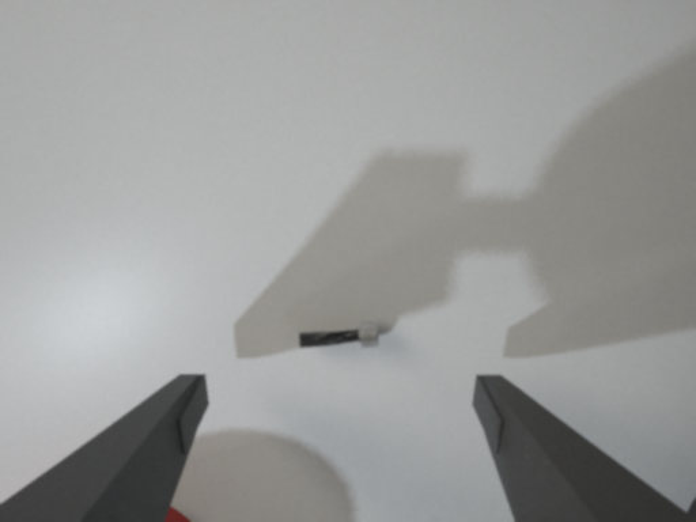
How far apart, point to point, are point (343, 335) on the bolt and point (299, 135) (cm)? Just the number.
7

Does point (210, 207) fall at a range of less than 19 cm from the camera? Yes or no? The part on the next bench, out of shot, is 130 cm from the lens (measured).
yes

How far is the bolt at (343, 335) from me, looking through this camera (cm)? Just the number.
14

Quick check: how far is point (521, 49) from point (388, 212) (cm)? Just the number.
6

